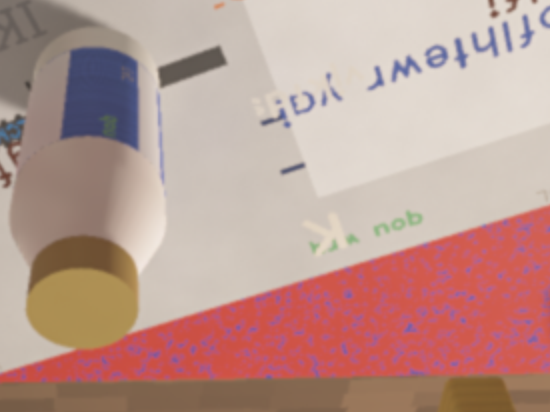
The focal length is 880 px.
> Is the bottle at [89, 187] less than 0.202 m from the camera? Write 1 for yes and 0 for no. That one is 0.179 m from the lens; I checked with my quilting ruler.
1
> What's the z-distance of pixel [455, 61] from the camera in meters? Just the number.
0.251
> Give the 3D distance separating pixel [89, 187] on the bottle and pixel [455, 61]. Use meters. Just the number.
0.12
